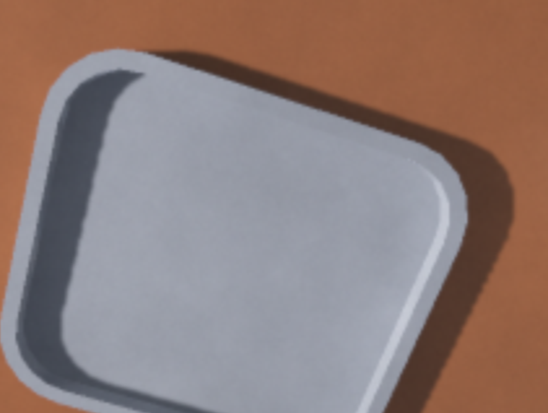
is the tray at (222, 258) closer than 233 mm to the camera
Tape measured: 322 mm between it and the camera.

No

